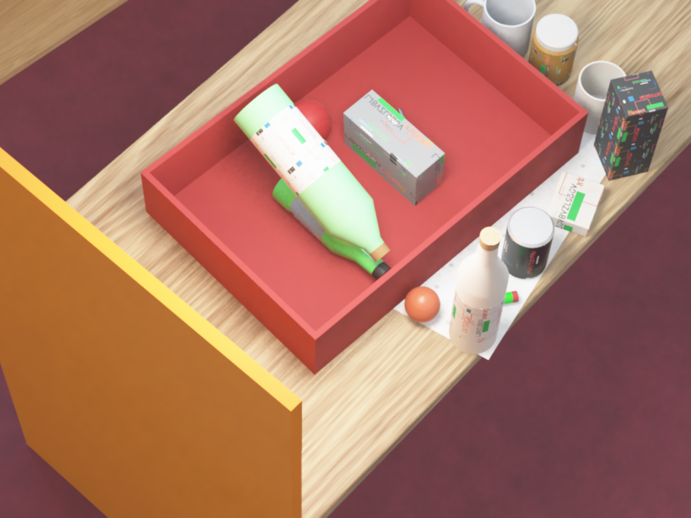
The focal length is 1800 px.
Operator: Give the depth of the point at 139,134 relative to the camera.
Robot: approximately 3.79 m
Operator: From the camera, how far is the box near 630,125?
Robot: approximately 2.83 m
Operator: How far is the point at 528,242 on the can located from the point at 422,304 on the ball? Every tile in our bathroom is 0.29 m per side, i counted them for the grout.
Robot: approximately 0.19 m
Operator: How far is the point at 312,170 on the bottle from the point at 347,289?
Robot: approximately 0.21 m
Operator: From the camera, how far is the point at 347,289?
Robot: approximately 2.85 m
